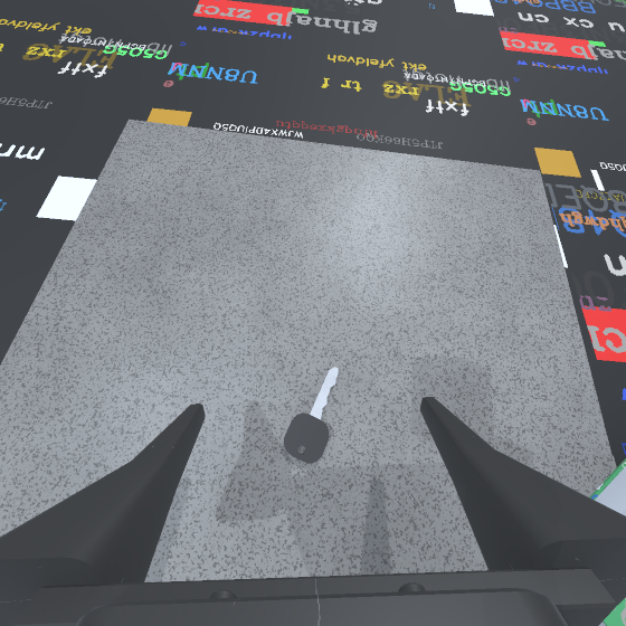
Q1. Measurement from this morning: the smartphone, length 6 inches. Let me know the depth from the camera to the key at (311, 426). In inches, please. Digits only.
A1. 5

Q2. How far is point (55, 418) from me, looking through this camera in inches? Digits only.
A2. 5

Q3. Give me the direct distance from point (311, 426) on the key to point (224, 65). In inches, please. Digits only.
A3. 12

